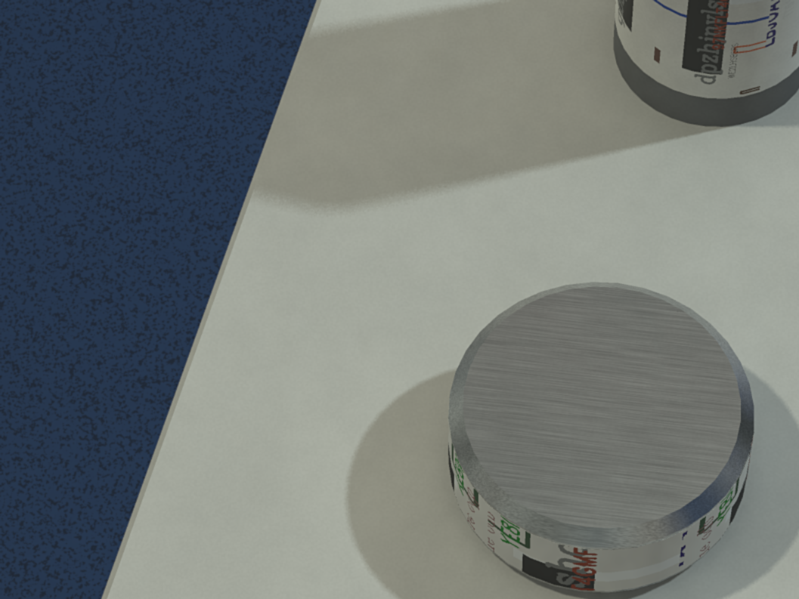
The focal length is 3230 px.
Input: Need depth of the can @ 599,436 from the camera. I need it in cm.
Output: It's about 88.7 cm away.
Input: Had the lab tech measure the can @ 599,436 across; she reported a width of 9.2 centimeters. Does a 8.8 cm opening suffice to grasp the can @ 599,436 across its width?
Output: nope
